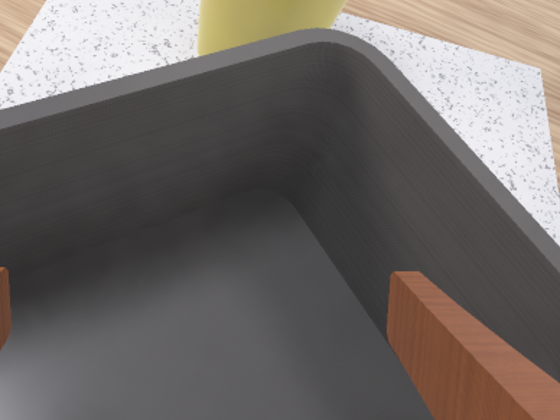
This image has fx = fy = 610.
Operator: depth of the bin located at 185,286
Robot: Approx. 0.22m.
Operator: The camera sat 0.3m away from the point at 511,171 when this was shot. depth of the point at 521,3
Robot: Approx. 0.38m.
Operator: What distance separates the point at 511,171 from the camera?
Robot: 0.3m.
